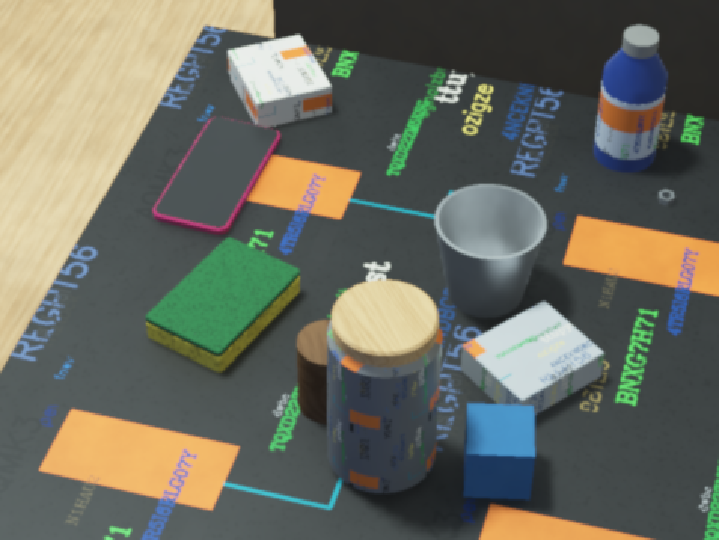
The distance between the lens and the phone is 1.6 m.
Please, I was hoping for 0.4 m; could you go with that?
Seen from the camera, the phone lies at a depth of 1.6 m.
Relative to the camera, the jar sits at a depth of 1.2 m.
